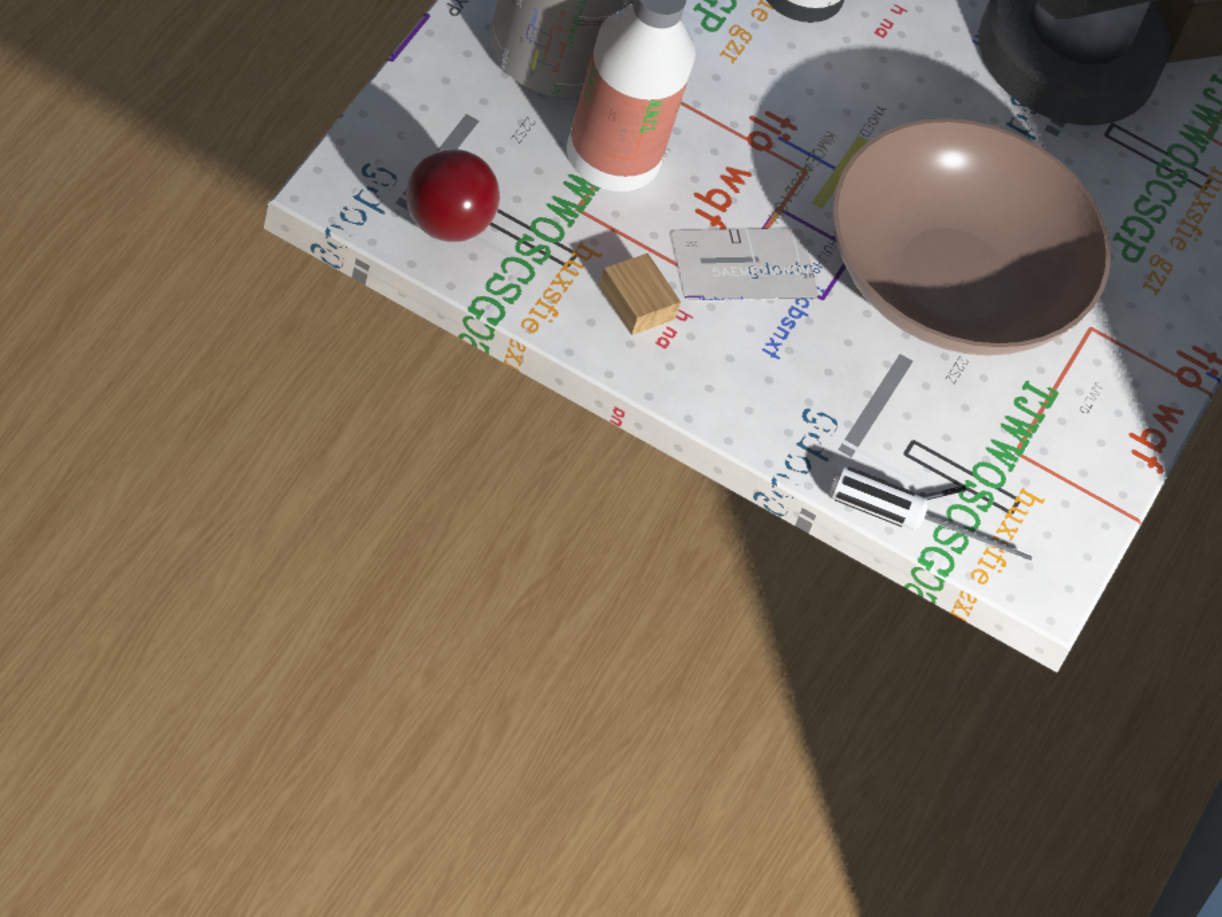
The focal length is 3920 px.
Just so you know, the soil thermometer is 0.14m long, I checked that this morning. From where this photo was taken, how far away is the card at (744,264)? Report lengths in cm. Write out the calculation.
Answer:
Actual size ≈ 8.5 cm
Opposite edges: (678, 266), (810, 262)
Size in the image = sqrt((810 - 678)^2 + (266 - 262)^2) = 132 px
Distance from the camera = focal length * actual size / size in the image = 3920 * 8.5 / 132 = 252.4 cm
